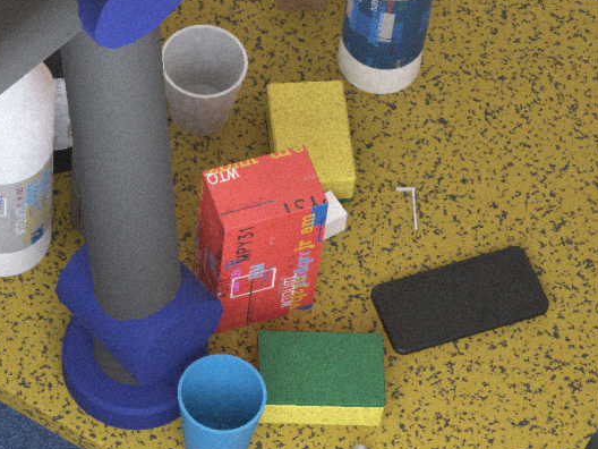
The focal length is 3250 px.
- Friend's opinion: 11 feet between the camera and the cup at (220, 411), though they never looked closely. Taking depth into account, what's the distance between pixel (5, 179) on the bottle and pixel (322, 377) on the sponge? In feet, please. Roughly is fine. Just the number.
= 1
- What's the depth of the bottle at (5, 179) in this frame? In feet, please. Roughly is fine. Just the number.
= 9
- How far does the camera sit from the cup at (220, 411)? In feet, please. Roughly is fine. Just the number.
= 9
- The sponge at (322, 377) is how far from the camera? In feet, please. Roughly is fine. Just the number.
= 9
